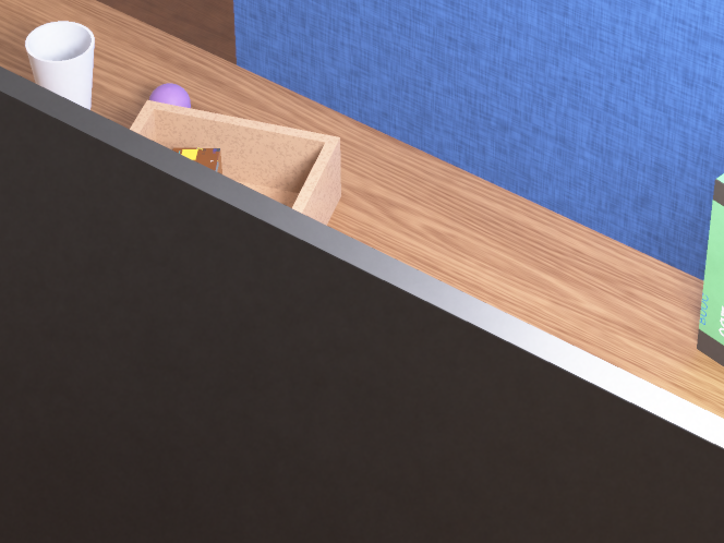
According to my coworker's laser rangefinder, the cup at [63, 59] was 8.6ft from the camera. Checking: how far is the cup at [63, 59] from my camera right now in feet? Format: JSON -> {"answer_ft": 8.6}
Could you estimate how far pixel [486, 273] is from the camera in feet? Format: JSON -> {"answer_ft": 8}
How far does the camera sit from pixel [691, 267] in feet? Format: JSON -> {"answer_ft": 9.7}
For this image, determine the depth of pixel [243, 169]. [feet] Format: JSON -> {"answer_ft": 8.3}
